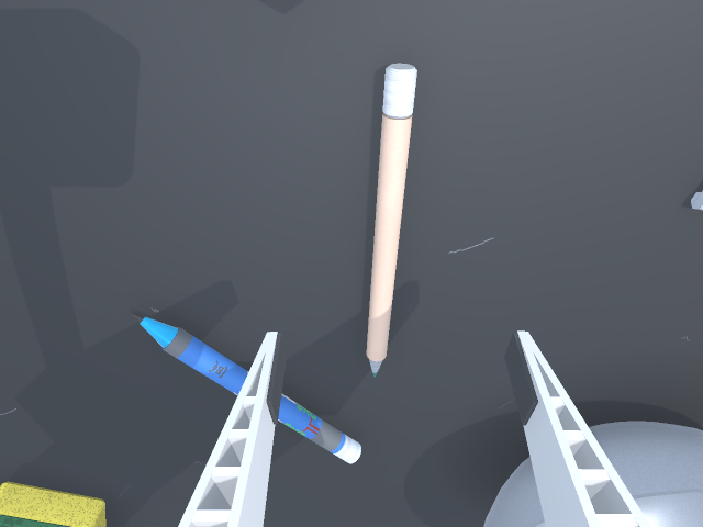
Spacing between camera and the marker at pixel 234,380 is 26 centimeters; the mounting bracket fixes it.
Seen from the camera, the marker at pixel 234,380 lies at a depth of 26 centimeters.
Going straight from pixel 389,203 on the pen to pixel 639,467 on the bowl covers 18 centimeters.
